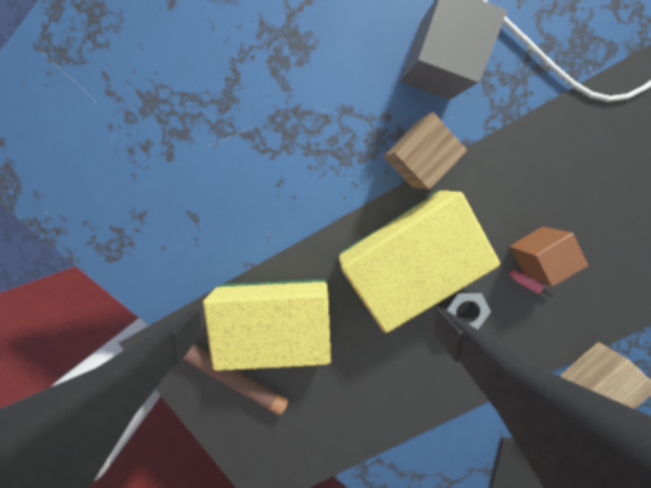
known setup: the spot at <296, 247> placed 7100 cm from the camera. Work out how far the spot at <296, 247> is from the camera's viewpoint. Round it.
Roughly 23 cm. The 7100 cm figure must have the wrong number or unit.
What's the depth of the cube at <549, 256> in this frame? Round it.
21 cm
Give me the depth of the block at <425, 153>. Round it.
19 cm
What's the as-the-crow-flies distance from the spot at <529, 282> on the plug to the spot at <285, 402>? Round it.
23 cm
